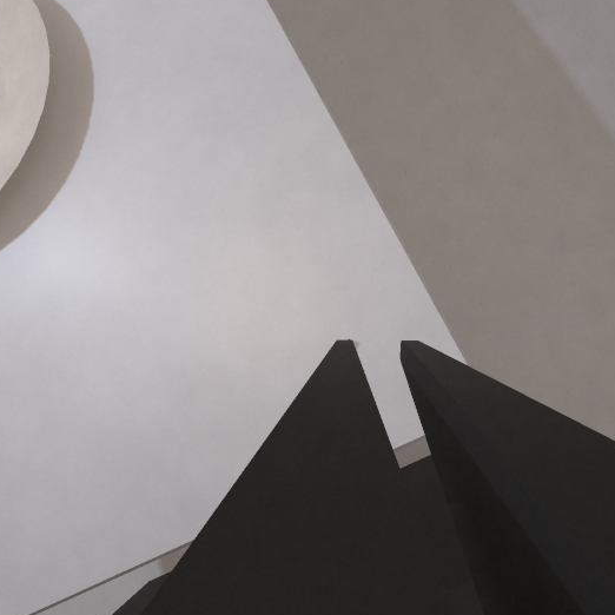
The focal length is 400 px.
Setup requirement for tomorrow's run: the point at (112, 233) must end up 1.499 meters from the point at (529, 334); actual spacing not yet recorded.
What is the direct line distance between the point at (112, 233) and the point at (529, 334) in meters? about 0.805 meters
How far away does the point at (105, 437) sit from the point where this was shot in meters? about 0.246 meters
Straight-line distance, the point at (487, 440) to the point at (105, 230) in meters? about 0.276 meters
